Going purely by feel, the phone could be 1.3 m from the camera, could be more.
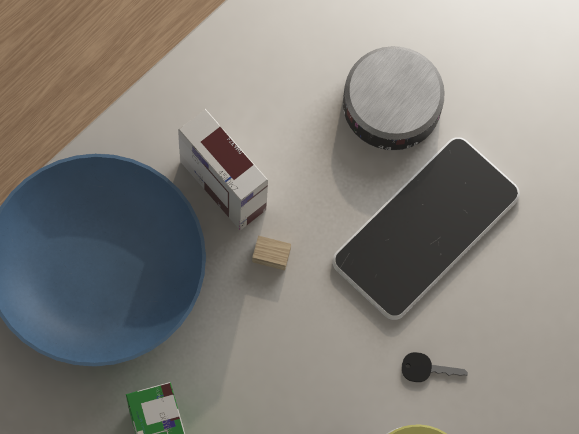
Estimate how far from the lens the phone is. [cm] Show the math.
True span: about 16.1 cm
Opposite edges: (360, 293), (491, 162)
Apparent span = sqrt((491 - 360)^2 + (293 - 162)^2) = 185 px
Focal length: about 2030 px
Distance = focal length * true span / apparent span = 2030 * 16.1 / 185 = 176.7 cm
